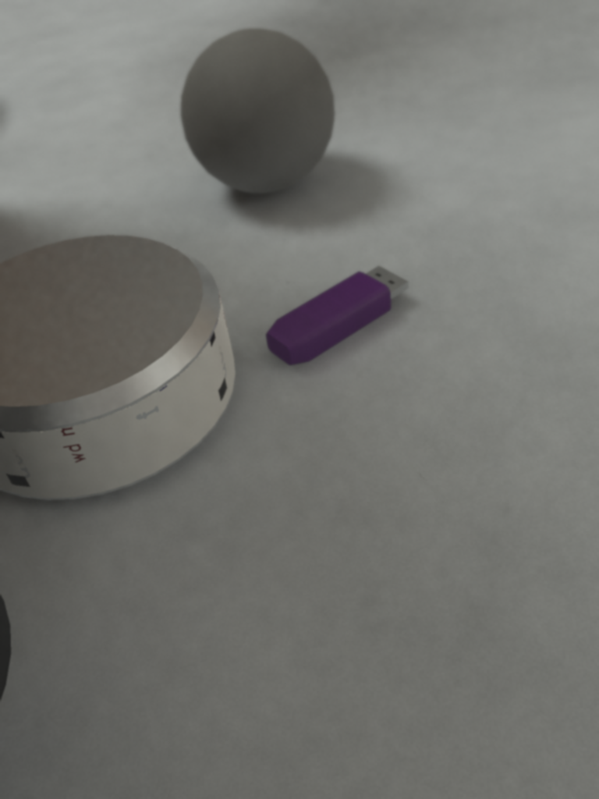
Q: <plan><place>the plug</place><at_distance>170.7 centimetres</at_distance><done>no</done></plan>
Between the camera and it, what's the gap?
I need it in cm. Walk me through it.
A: Physical size ≈ 1.7 cm
Edges: (323, 291), (350, 335)
Size in pixels = √((350 - 323)² + (335 - 291)²) = 52 px
Focal length ≈ 770 px
Depth = focal length · physical size / size in pixels = 770 · 1.7 / 52 = 25.2 cm
